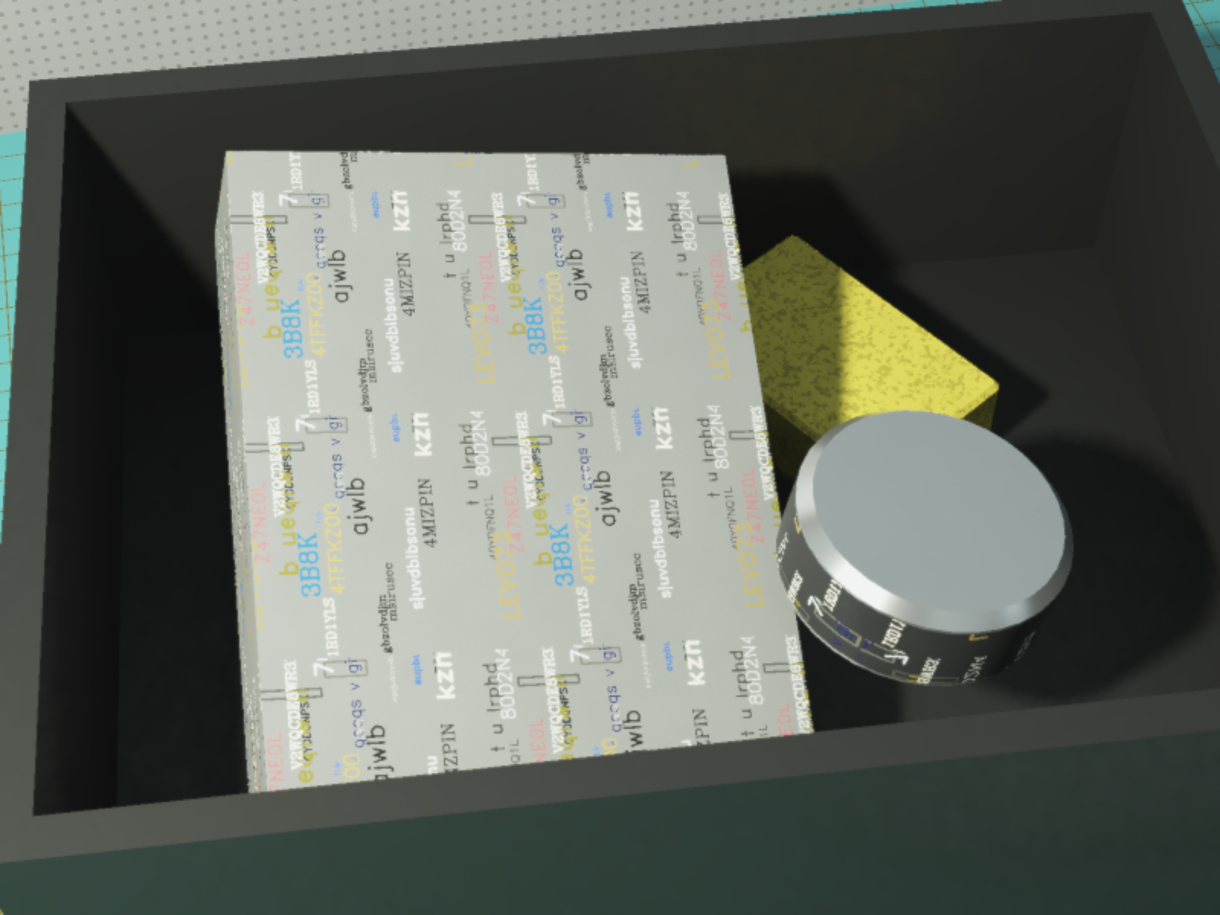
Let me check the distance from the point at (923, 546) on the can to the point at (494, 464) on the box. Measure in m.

about 0.13 m

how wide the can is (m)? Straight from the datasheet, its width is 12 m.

I think there's been a mix-up: it looks like 0.082 m, not 12 m.

